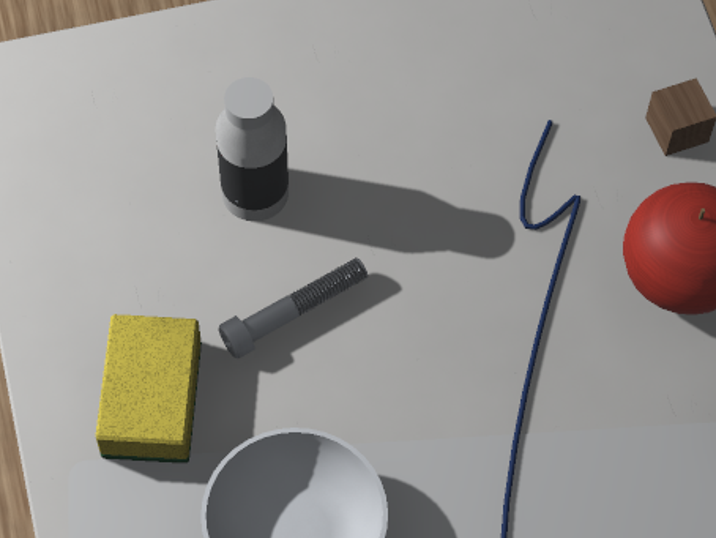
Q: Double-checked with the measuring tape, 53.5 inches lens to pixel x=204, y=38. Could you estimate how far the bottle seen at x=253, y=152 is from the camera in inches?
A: 48 inches from the camera.
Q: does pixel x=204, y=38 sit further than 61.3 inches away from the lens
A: no
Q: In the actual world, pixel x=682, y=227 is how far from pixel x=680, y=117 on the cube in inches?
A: It comes to 4.6 inches.
